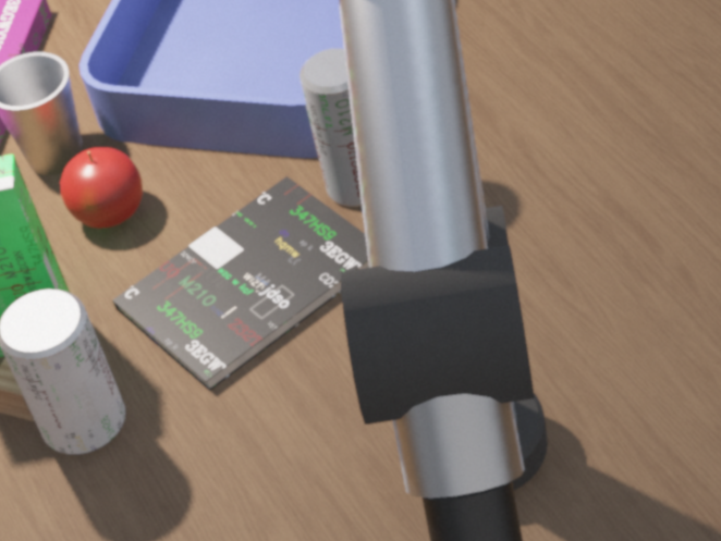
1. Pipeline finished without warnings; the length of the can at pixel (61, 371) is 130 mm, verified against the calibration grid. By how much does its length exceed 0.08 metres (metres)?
0.05 metres
